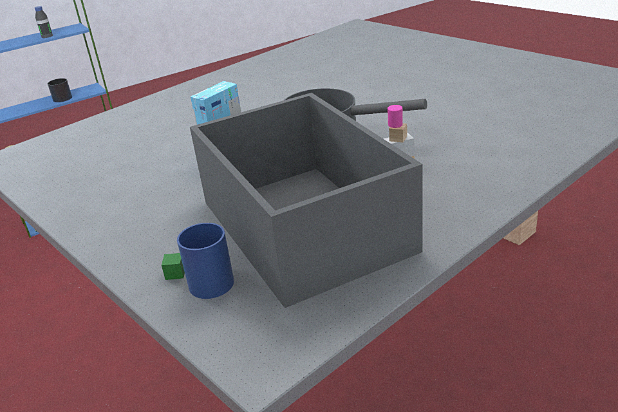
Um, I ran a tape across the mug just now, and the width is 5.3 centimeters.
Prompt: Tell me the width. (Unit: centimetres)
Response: 5.3 centimeters

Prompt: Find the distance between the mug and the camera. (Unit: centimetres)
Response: 71.8 centimeters

